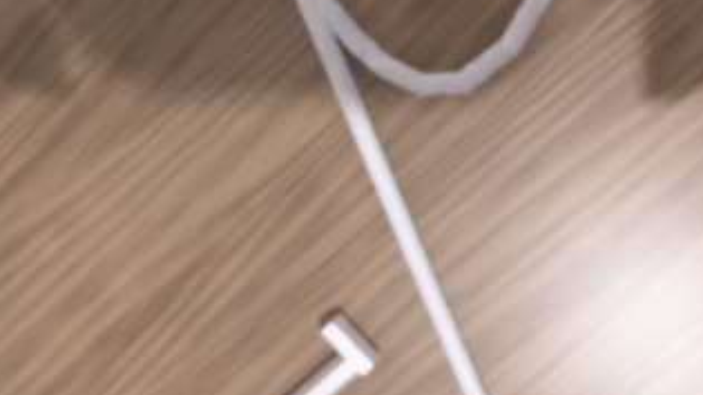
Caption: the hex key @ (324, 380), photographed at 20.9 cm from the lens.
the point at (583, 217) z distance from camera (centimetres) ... 20
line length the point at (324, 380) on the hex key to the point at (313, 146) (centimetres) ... 4.5
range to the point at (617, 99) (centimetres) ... 19.5
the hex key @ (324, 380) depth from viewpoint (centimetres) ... 20.9
